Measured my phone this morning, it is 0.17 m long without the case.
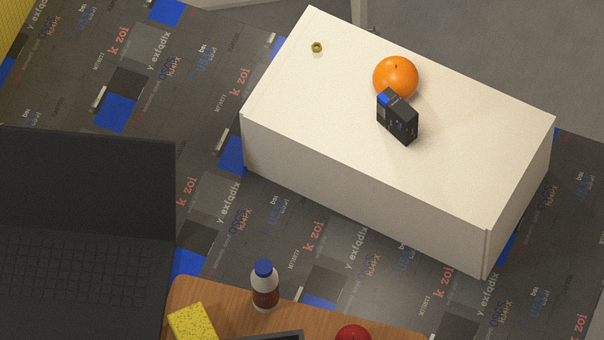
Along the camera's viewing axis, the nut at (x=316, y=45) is 3.77 m out.
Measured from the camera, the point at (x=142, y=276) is 3.76 m away.
